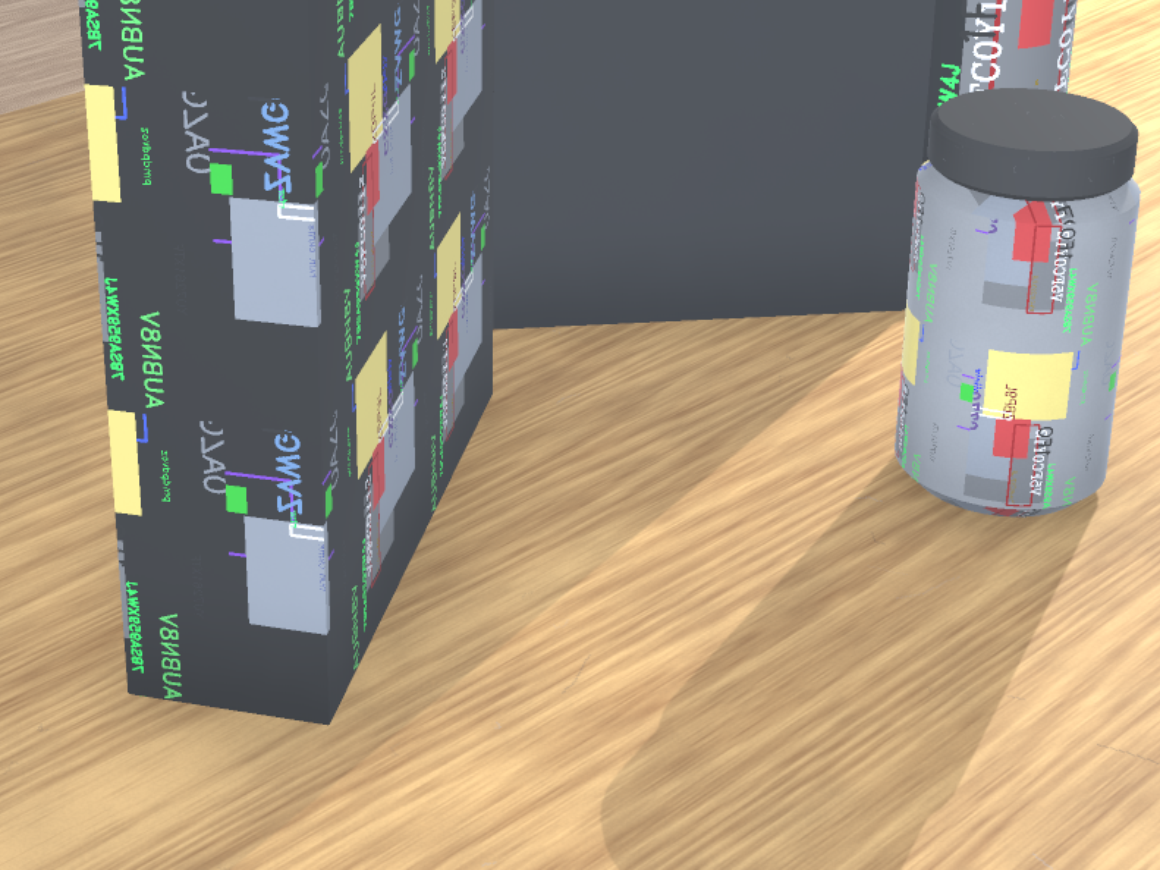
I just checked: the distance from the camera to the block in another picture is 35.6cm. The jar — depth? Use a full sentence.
The range from the camera to the jar is 62.1cm.

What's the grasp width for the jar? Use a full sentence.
The jar measures 6.1cm across.

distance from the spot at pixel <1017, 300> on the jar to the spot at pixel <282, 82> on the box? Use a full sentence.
As the crow flies, the spot at pixel <1017, 300> on the jar to the spot at pixel <282, 82> on the box is 24.4cm.

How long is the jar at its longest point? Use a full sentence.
The span of the jar along its longest direction is 12.5cm.

